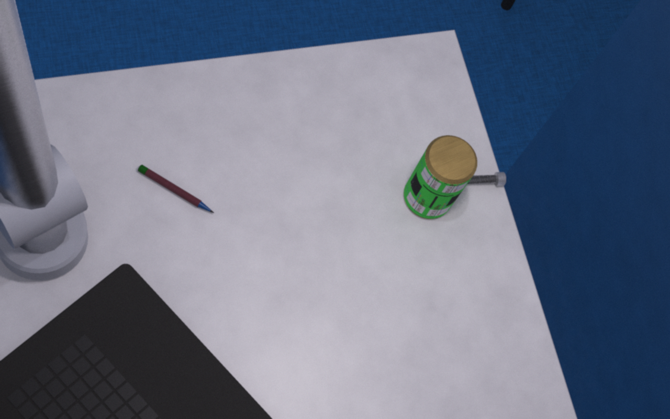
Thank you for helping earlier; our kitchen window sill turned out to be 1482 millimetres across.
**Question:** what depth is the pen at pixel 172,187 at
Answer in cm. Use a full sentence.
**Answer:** The camera sees the pen at pixel 172,187 at a depth of 131.8 centimetres.

